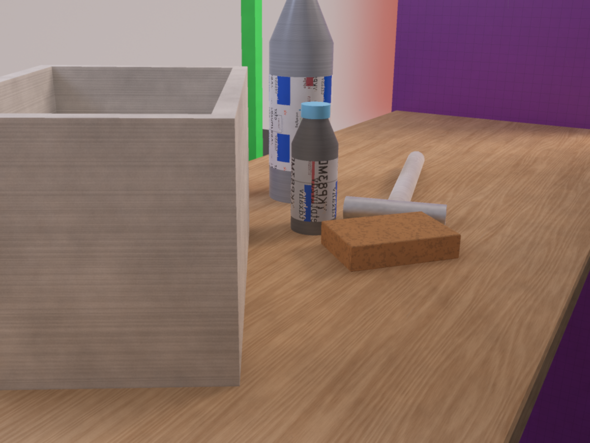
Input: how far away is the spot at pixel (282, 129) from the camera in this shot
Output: Roughly 0.756 m
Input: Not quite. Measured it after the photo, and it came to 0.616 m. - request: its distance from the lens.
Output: 0.616 m
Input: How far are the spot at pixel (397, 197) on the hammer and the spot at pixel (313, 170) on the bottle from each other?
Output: Roughly 0.098 m
